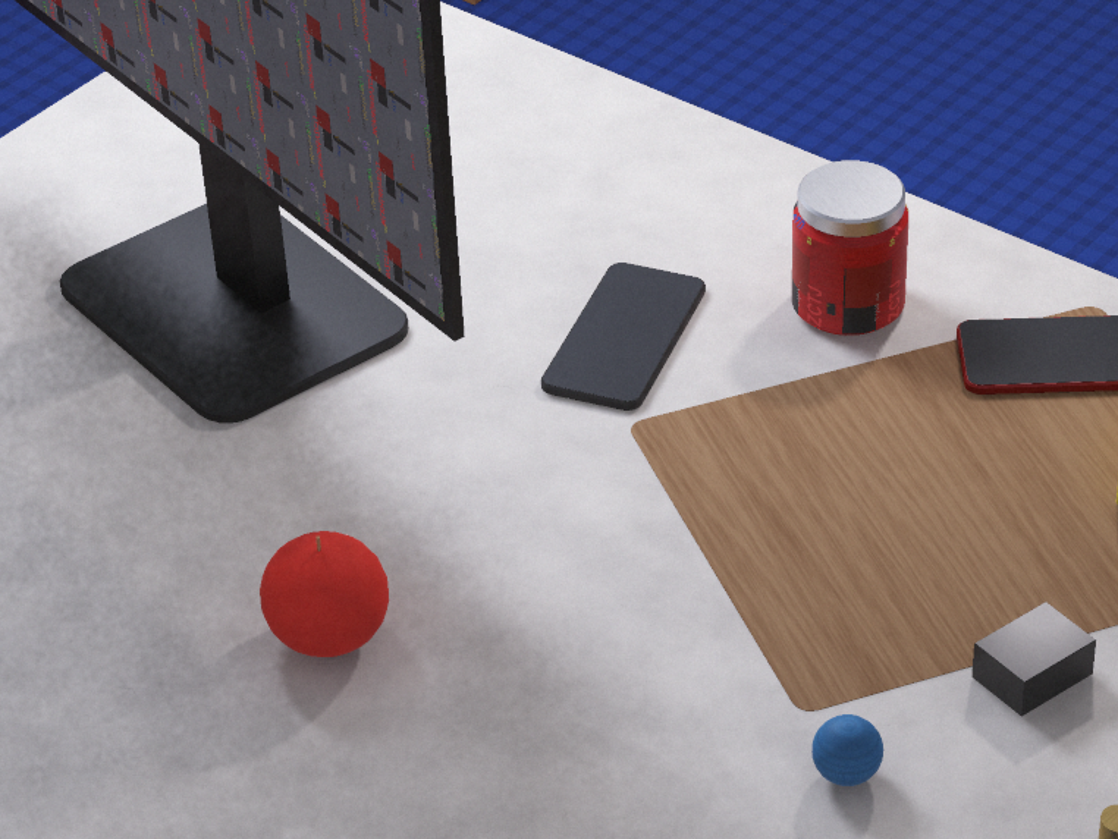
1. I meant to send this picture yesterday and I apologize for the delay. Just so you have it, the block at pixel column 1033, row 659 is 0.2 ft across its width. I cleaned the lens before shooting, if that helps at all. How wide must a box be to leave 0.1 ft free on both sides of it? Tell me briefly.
It works out to 0.4 ft.
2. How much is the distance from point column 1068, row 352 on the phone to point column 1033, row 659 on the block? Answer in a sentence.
A string stretched from point column 1068, row 352 on the phone to point column 1033, row 659 on the block would measure 1 ft.
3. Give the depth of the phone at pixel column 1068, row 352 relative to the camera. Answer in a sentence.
The range from the camera to the phone at pixel column 1068, row 352 is 6.3 ft.
